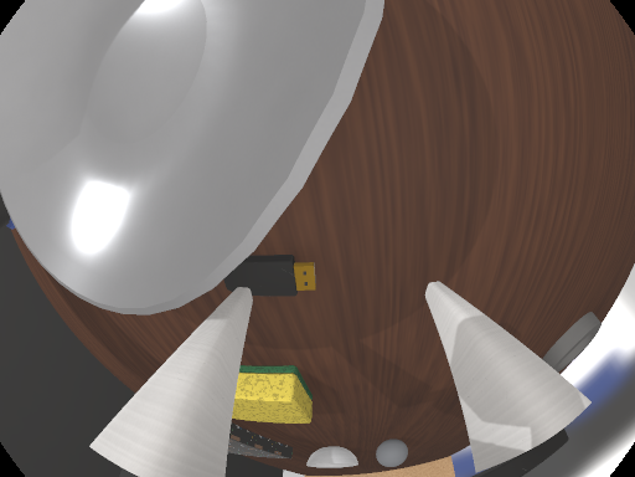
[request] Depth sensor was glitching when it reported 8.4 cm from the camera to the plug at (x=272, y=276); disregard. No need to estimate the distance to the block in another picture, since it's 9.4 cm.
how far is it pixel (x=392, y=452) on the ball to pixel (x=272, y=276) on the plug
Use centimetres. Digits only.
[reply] 39.5
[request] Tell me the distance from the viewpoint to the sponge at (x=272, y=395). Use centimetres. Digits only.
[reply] 13.1
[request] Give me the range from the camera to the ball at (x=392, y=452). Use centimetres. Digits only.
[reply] 25.7
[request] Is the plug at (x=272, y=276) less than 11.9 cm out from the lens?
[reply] Yes
